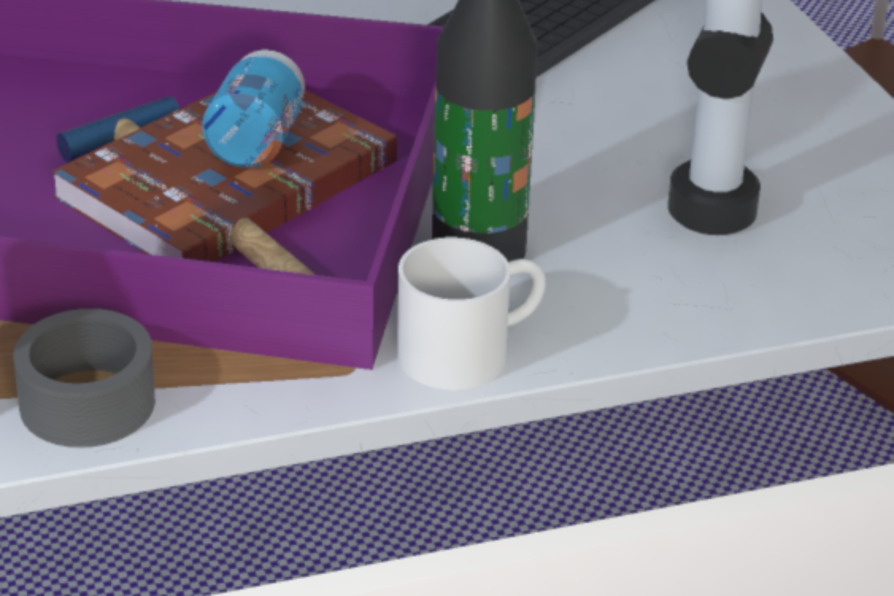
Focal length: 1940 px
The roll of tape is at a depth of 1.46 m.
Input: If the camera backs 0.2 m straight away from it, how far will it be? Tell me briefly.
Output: That would be 1.66 m.
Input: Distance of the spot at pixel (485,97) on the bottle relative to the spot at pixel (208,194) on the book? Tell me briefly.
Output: Straight line: 0.27 m.
